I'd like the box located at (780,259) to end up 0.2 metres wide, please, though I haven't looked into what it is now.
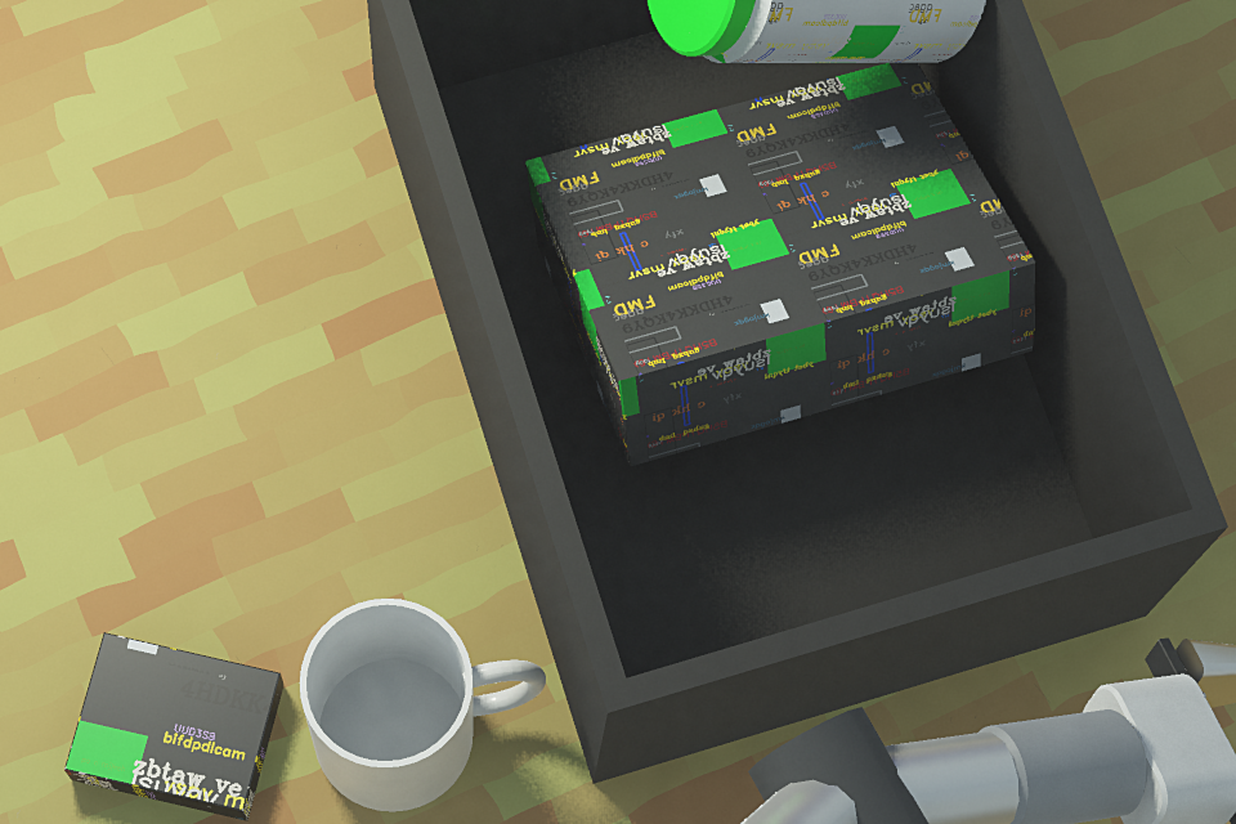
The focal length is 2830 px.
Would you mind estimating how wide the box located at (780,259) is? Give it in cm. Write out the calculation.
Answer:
Distance from the camera: about 143.0 cm
Opposite edges: (568, 316), (994, 193)
Size in pixels = sqrt((994 - 568)^2 + (316 - 193)^2) = 443 px
Actual size = distance from the camera * size in pixels / focal length = 143.0 * 443 / 2830 = 22.4 cm
